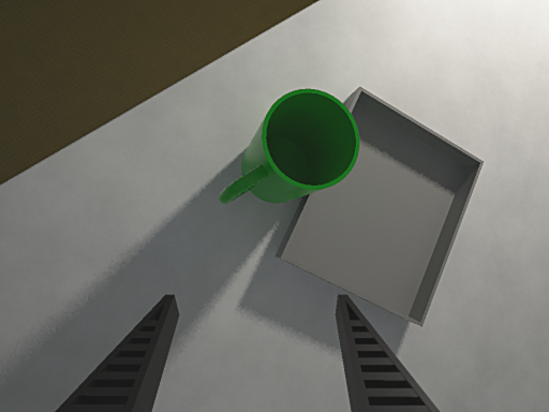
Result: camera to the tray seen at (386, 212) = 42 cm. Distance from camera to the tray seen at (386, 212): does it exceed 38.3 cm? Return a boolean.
True
